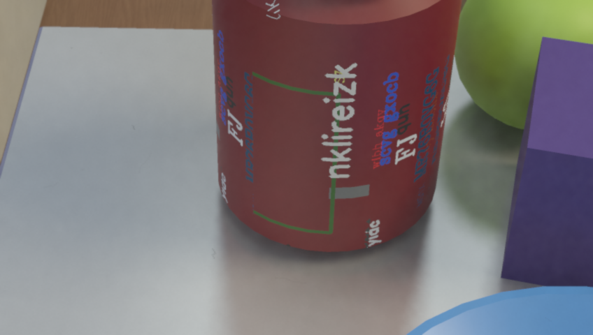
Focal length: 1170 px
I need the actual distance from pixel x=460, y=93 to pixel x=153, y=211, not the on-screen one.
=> Approximately 132 mm.
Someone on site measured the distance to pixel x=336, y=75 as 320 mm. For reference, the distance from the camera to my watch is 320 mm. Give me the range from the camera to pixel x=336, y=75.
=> I'll go with the given 320 mm.
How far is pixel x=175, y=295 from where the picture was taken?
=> The camera is 361 mm from pixel x=175, y=295.
